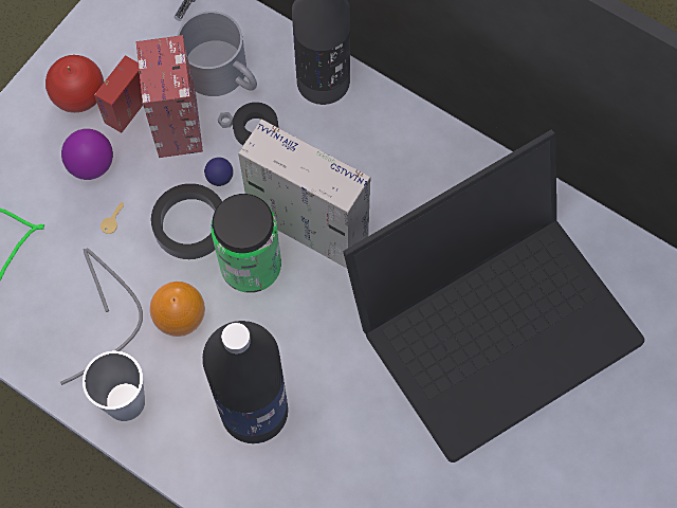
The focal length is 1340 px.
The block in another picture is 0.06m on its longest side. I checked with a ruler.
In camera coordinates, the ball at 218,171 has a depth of 1.81m.
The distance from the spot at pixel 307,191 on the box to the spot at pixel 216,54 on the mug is 0.38m.
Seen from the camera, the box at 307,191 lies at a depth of 1.64m.
